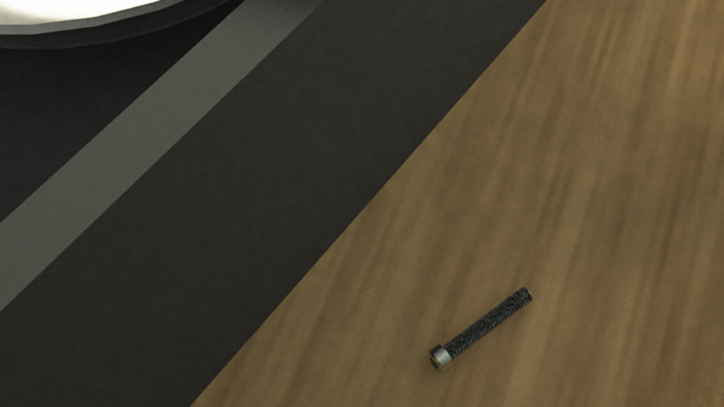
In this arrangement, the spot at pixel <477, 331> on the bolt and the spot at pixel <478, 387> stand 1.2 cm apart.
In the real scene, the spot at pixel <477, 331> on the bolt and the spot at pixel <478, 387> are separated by 1.2 cm, point to point.
